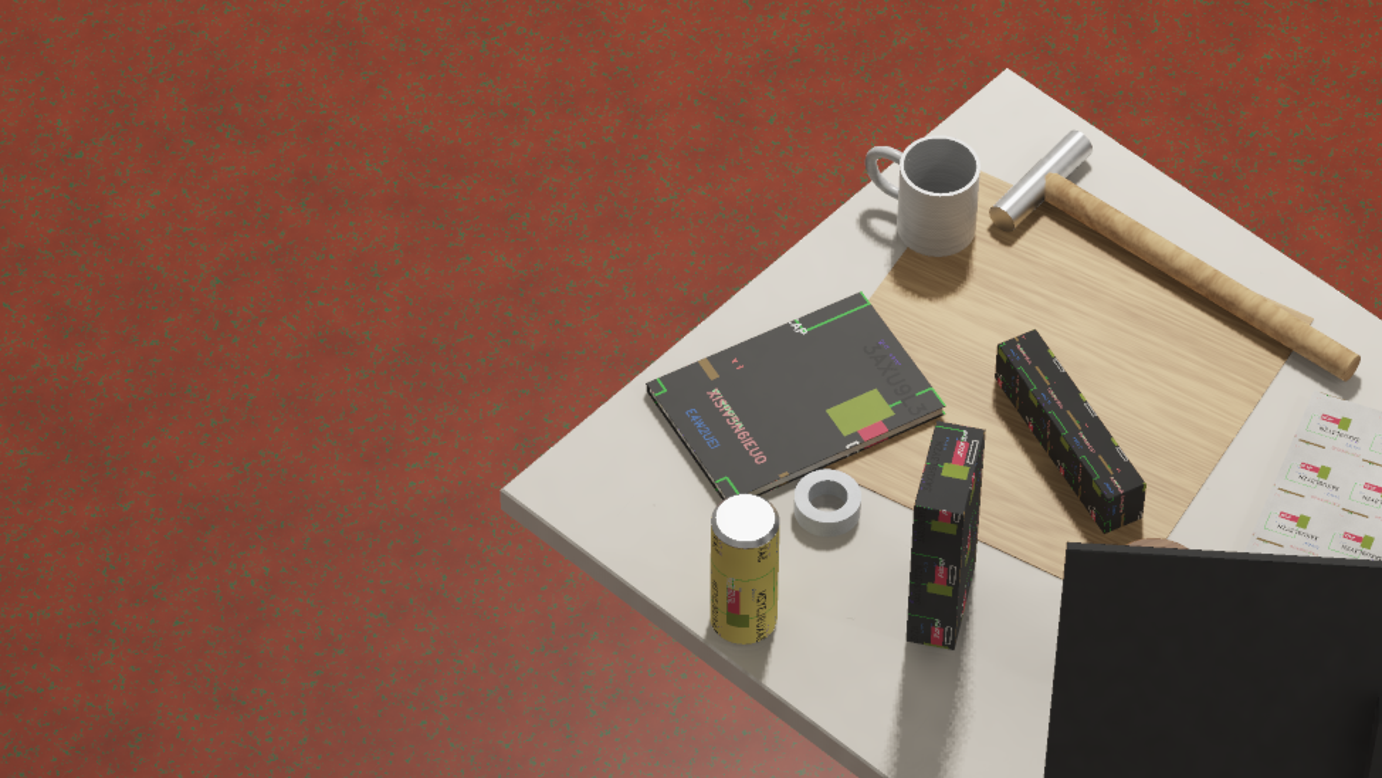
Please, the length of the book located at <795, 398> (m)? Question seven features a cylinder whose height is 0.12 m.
0.2 m.
